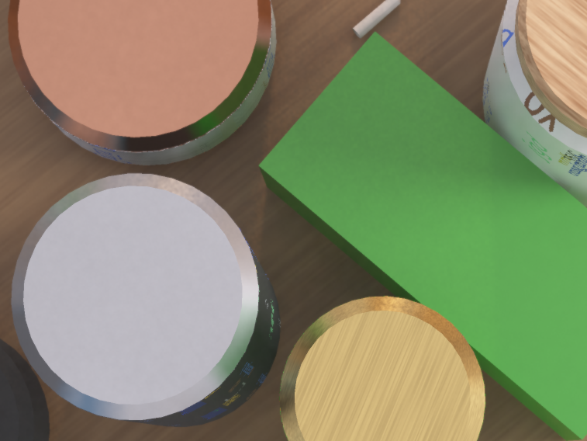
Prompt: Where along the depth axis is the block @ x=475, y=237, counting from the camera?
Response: 0.545 m

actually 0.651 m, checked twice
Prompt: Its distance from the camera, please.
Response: 0.651 m

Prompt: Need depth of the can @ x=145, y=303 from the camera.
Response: 0.56 m

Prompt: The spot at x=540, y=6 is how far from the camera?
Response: 0.576 m

